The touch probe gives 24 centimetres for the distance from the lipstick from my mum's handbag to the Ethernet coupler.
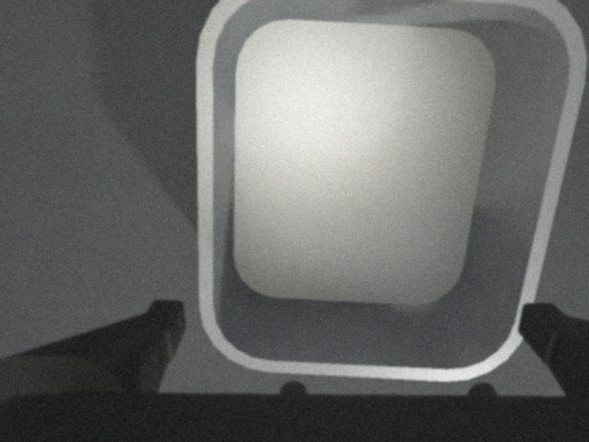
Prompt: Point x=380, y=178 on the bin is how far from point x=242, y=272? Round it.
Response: 8 centimetres

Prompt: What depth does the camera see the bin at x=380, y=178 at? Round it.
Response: 20 centimetres

